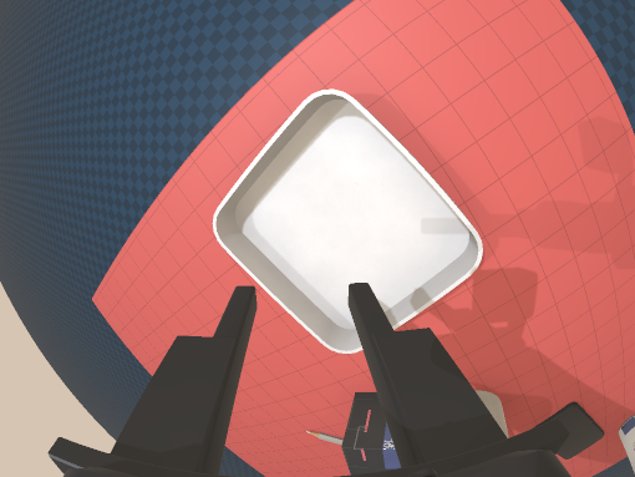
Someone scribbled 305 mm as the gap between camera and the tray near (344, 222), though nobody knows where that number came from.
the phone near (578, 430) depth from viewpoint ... 240 mm
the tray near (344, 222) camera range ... 241 mm
